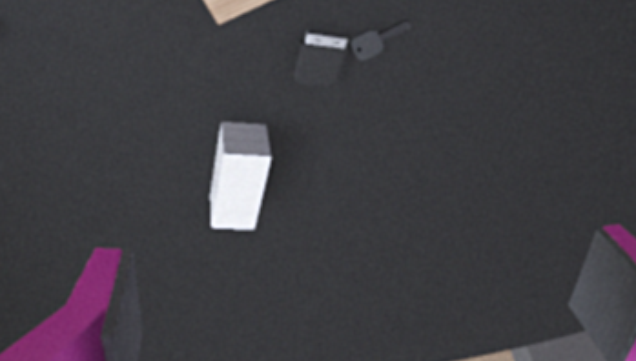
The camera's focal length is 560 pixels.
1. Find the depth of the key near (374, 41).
42.7 centimetres
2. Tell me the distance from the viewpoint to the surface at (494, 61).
46.7 centimetres
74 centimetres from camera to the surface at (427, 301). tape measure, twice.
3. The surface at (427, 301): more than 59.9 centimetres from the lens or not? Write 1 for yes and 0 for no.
1
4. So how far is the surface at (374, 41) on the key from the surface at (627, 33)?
26.8 centimetres
